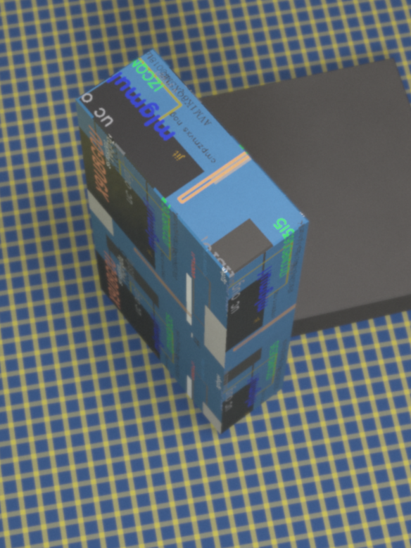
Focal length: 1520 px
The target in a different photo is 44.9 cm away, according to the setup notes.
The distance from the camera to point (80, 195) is 73.4 cm.
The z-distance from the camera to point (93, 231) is 65.6 cm.
